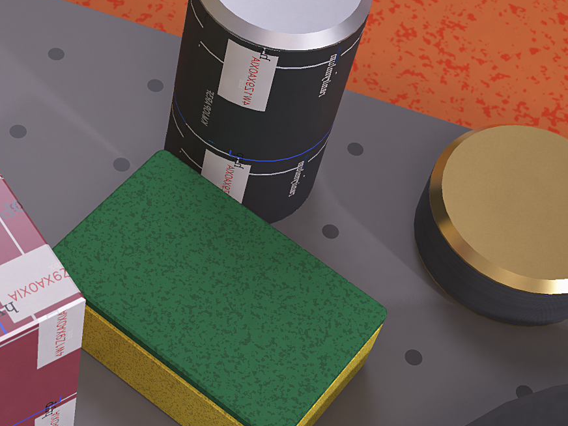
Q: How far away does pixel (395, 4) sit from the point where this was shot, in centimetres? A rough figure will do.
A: Maybe 151 centimetres.
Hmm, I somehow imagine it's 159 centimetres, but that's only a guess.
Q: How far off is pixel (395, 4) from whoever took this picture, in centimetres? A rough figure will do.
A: Close to 151 centimetres.
